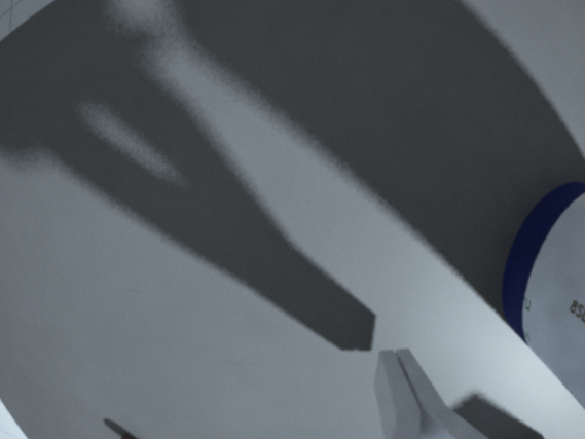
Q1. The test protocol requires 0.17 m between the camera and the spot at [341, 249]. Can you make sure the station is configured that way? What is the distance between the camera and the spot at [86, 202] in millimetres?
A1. 99 millimetres

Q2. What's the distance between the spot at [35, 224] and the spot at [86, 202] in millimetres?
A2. 34 millimetres

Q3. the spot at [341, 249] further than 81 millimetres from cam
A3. yes

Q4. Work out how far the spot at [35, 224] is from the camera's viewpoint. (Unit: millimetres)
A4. 103 millimetres

